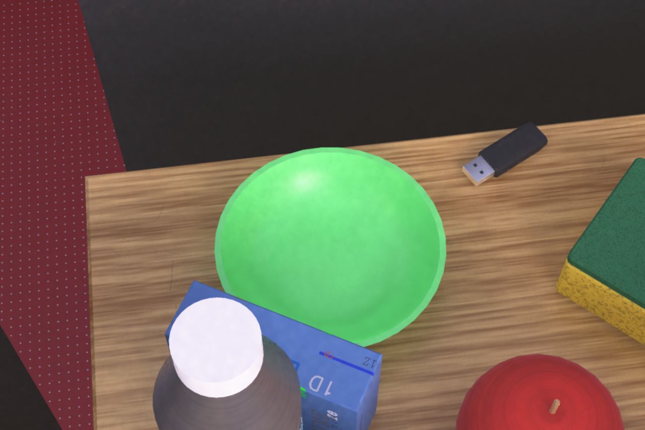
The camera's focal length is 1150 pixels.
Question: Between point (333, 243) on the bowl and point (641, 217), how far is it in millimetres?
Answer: Approximately 149 mm.

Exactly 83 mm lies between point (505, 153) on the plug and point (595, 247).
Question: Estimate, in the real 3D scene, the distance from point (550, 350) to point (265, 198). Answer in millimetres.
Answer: Approximately 158 mm.

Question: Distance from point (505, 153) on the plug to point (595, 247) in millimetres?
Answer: 83 mm.

